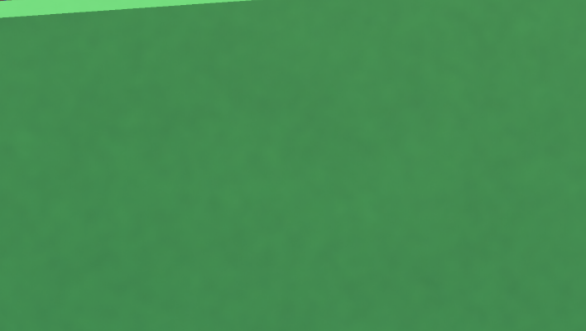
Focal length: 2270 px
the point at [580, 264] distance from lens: 99.3 cm
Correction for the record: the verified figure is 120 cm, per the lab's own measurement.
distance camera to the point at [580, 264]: 120 cm
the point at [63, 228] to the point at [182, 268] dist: 6.6 cm
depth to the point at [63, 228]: 113.9 cm
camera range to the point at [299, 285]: 117.6 cm
